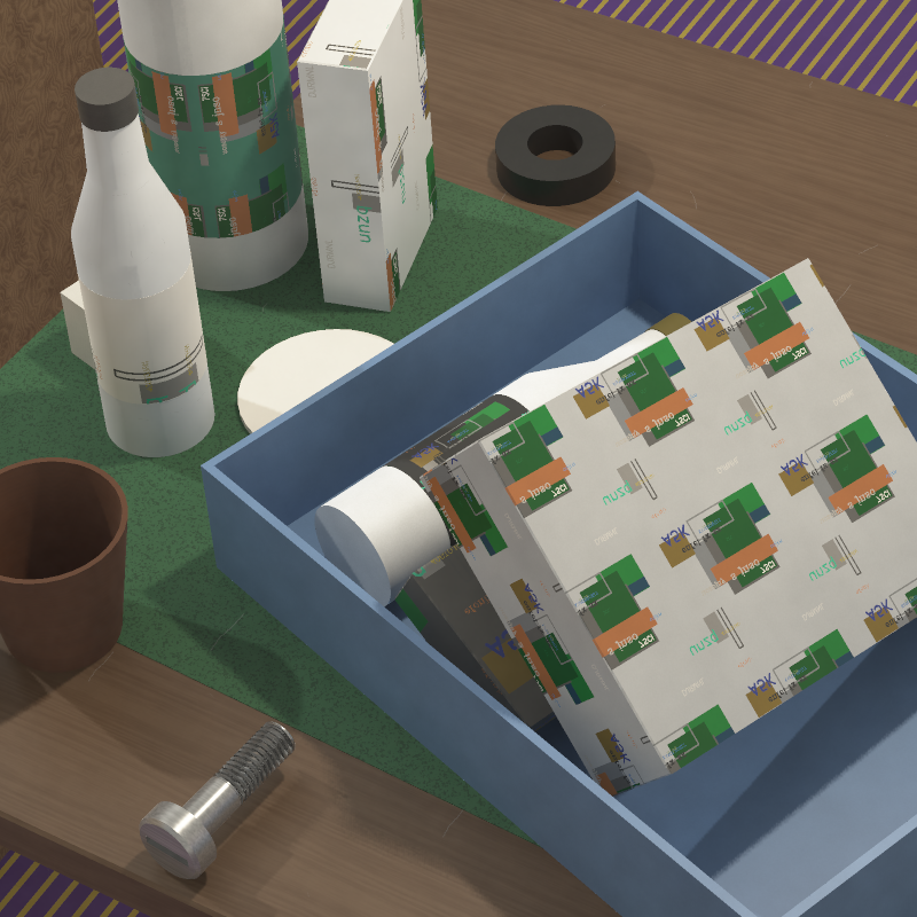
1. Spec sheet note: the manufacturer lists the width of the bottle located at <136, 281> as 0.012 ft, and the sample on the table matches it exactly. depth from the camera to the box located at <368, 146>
Roughly 5.6 ft from the viewpoint.
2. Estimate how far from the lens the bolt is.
Close to 5 ft.
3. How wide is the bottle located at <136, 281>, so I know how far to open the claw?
0.012 ft can't be right. It looks like about 0.2 ft.
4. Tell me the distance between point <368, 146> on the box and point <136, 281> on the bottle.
About 0.5 ft, straight-line.
